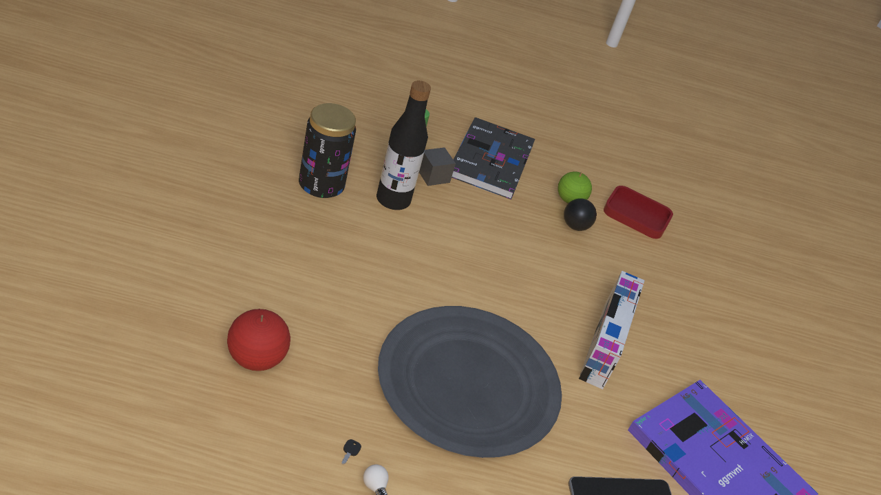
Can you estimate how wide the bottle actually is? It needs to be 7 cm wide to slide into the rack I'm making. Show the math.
Distance ≈ 148.8 cm
Edge pixels: (389, 140), (424, 149)
Size in the image = sqrt((424 - 389)^2 + (149 - 140)^2) = 36 px
Focal length ≈ 940 px
Real size = distance * size in the image / focal length = 148.8 * 36 / 940 = 5.7 cm
